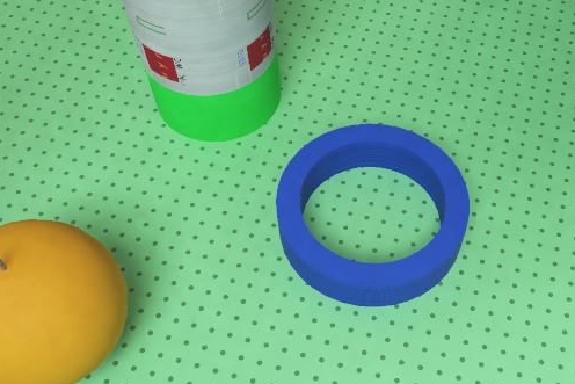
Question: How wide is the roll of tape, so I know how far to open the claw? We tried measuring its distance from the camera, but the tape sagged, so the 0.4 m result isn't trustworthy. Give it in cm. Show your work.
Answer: Depth ~ 35.8 cm
Opposite edges: (277, 215), (468, 215)
Size in the image = 468 - 277 = 191 px
Focal length ~ 700 px
Actual size = depth * size in the image / focal length = 35.8 * 191 / 700 = 9.8 cm
